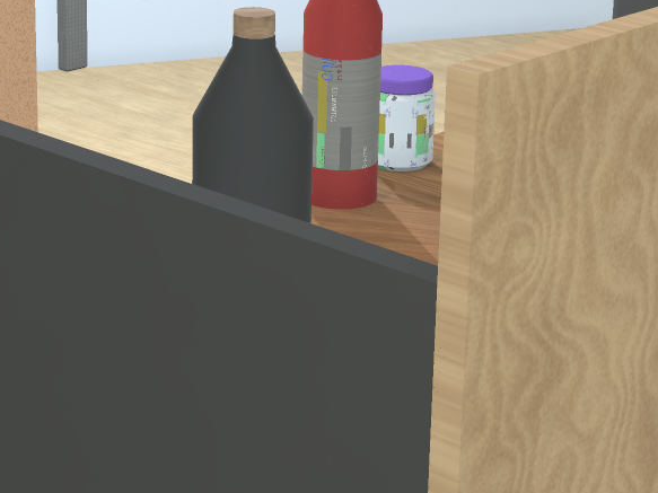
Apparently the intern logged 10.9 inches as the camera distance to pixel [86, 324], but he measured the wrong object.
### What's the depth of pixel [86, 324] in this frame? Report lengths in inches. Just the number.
49.8

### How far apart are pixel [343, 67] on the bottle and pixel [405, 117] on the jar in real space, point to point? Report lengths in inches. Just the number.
6.6

